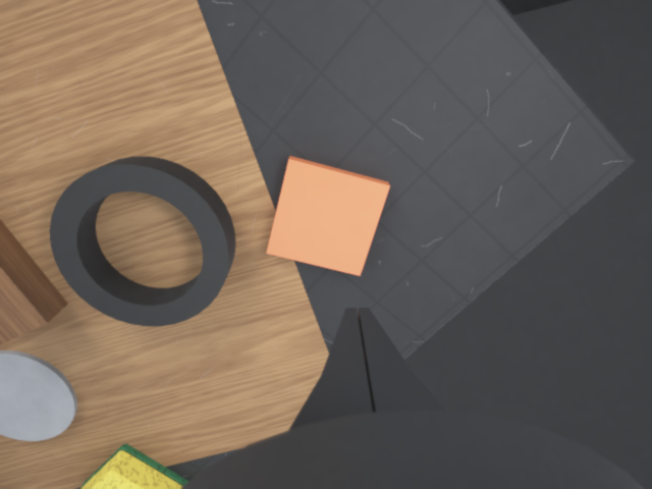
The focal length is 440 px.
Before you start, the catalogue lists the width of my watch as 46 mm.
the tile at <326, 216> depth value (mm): 274
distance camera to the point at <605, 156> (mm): 271
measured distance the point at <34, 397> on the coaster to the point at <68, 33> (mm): 265
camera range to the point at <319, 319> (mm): 315
